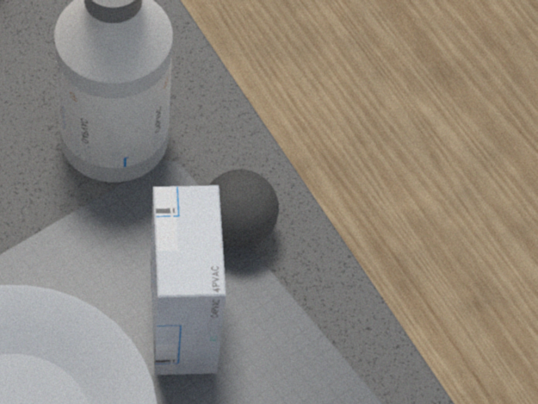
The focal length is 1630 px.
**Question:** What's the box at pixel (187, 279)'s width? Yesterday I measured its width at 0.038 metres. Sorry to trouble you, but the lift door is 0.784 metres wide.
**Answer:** 0.038 metres

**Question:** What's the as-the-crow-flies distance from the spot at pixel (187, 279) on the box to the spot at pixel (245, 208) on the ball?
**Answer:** 0.092 metres

